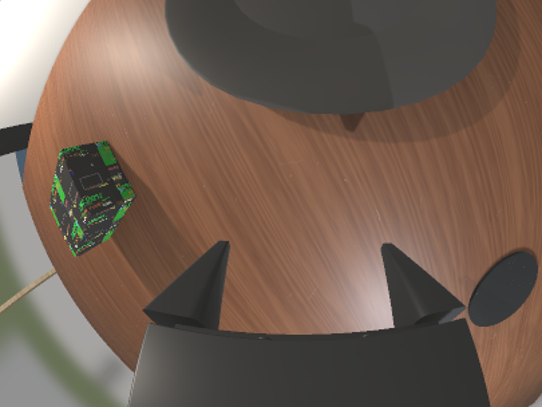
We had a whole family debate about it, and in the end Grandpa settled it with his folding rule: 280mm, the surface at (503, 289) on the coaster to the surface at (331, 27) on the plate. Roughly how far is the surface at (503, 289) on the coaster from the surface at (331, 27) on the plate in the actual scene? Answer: 280mm.
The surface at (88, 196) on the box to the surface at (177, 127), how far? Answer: Approximately 107mm.
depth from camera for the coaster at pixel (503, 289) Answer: Approximately 125mm.
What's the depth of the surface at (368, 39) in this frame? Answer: Approximately 113mm.
